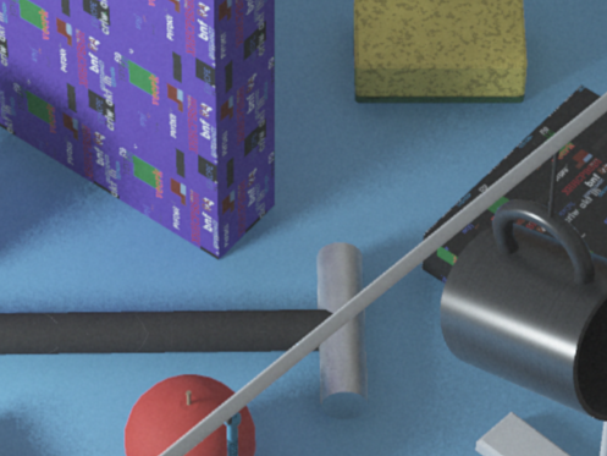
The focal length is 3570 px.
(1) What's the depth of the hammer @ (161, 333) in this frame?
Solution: 2.07 m.
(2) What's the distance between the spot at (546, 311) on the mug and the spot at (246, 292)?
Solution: 0.4 m.
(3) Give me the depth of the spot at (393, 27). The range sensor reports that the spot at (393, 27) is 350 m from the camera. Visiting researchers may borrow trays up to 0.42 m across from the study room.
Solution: Roughly 2.2 m. The 350 m figure must have the wrong number or unit.
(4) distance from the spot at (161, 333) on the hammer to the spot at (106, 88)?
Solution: 0.15 m.
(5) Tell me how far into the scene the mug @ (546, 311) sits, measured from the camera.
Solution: 1.74 m.
